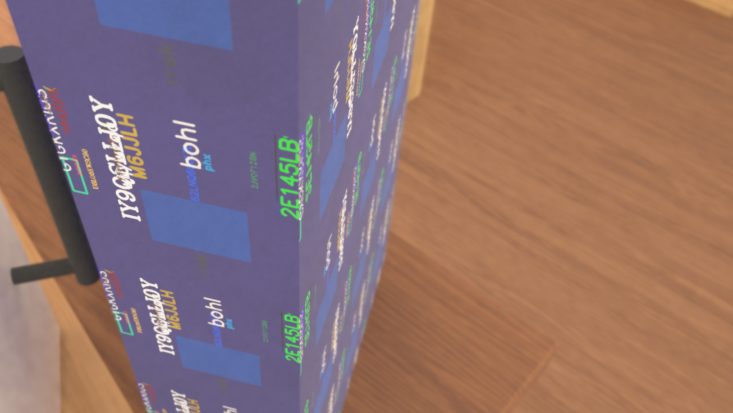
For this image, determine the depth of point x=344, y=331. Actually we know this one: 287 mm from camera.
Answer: 287 mm
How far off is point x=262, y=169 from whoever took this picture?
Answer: 138 mm
